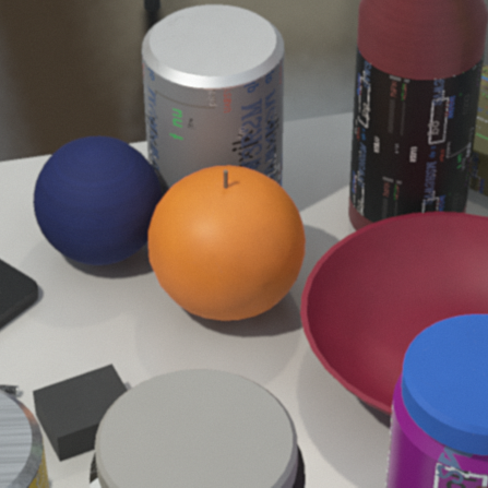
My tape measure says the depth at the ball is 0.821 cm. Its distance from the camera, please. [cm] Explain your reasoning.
0.821 cm can't be right, so I'll go by the picture.
Actual size ≈ 6.4 cm
Opposite edges: (36, 180), (152, 218)
Size in pixels = √((152 - 36)² + (218 - 180)²) = 122 px
Focal length ≈ 1570 px
Distance = focal length · actual size / size in pixels = 1570 · 6.4 / 122 = 82.4 cm
